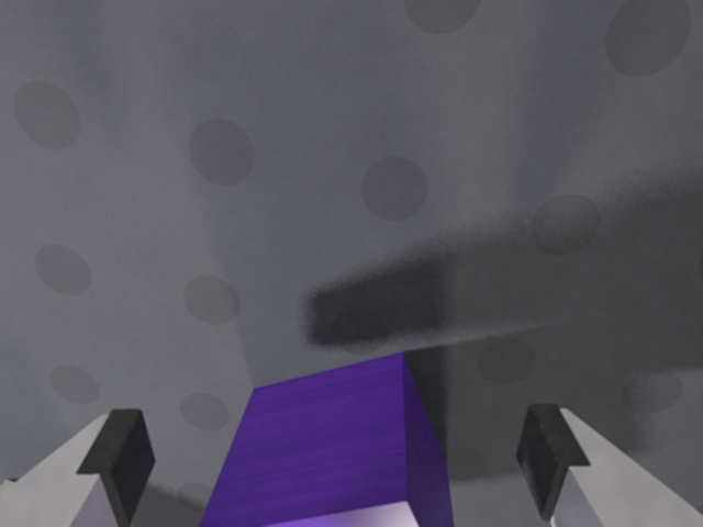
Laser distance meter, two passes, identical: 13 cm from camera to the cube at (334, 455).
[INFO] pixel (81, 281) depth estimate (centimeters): 15.9
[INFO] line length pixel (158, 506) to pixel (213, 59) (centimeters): 19
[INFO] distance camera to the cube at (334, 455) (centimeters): 13
